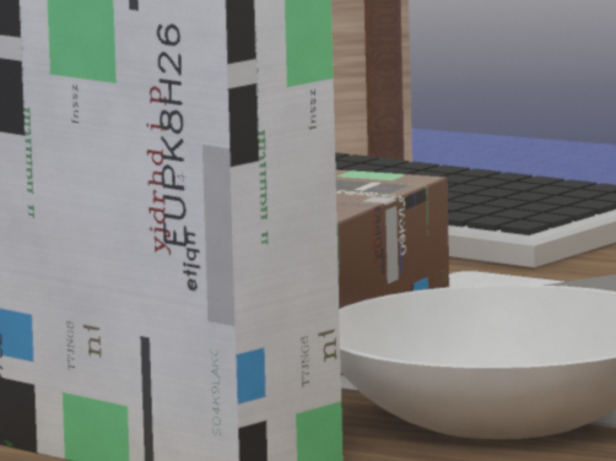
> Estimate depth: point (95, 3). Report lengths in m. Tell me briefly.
Around 1.47 metres.
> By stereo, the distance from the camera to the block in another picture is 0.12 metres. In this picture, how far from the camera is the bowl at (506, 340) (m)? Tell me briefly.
About 1.61 metres from the camera.
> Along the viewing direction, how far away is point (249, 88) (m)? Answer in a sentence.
It's roughly 1.43 metres from the lens.
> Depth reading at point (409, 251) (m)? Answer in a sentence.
That's 1.69 metres.
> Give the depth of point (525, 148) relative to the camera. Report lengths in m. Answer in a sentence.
It's roughly 6.77 metres from the lens.
